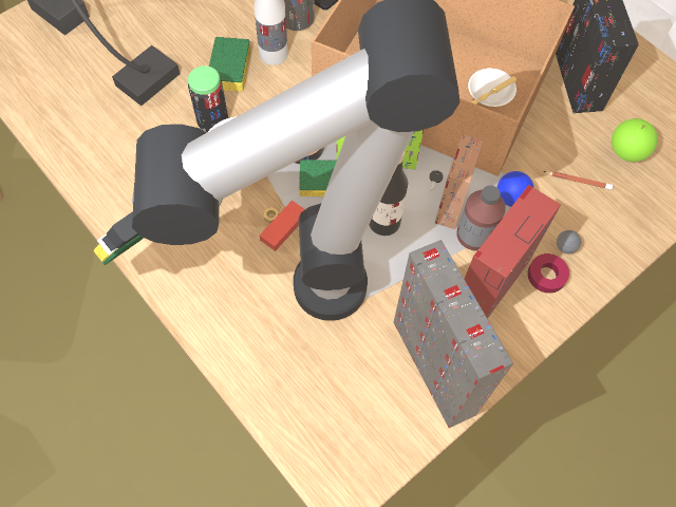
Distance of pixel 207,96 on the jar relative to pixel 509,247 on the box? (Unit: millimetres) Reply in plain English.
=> roughly 619 mm
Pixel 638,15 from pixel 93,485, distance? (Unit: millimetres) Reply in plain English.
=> Just about 2131 mm.
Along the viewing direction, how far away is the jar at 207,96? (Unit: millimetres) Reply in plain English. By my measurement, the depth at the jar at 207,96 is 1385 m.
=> About 1385 mm, going by the photo. Is 1385 m a typo?
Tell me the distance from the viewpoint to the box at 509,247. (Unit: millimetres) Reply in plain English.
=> Around 1146 mm.
